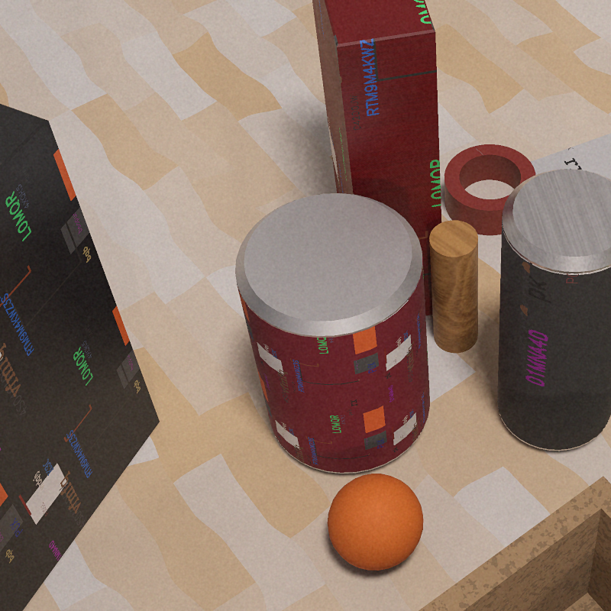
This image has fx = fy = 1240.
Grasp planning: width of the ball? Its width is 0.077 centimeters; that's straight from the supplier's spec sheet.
0.077 centimeters can't be right. It looks like about 4 centimeters.

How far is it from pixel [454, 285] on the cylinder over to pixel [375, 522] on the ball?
12 centimeters

